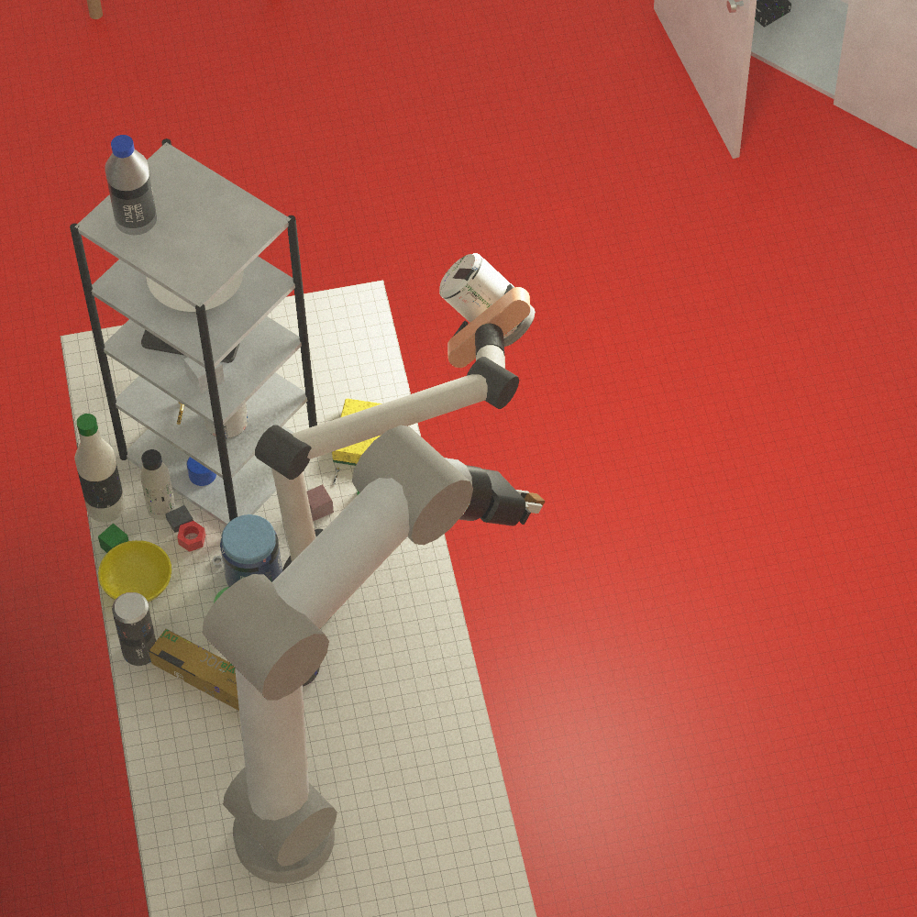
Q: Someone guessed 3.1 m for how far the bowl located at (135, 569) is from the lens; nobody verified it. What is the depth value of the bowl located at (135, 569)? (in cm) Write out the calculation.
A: Physical size ≈ 10.9 cm
Endpoints: (99, 568), (171, 572)
Size in pixels = √((171 − 99)² + (572 − 568)²) = 72 px
Focal length ≈ 2660 px
Distance from the camera = focal length × physical size / size in pixels = 2660 × 10.9 / 72 = 402.7 cm
